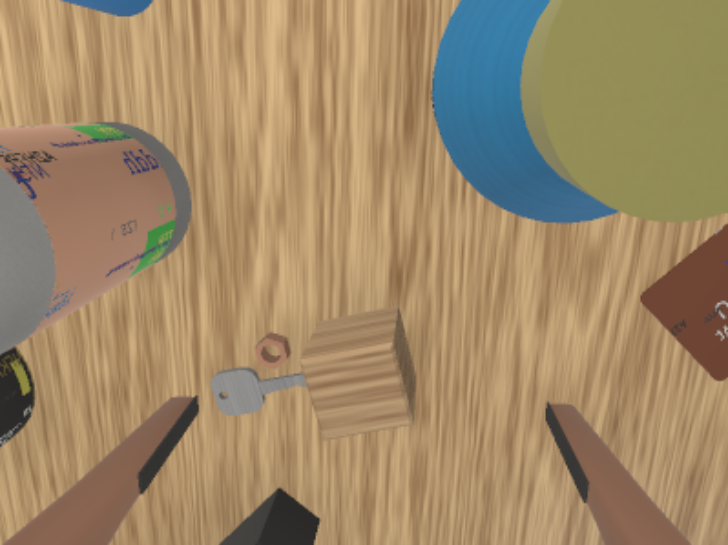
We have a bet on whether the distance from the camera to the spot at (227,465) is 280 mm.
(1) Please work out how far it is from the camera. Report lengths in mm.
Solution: The camera is 270 mm from the spot at (227,465).
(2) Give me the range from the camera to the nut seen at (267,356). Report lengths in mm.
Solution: The camera is 248 mm from the nut seen at (267,356).
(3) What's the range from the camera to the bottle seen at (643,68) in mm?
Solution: About 54 mm from the camera.
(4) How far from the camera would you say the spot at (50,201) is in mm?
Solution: The camera is 153 mm from the spot at (50,201).
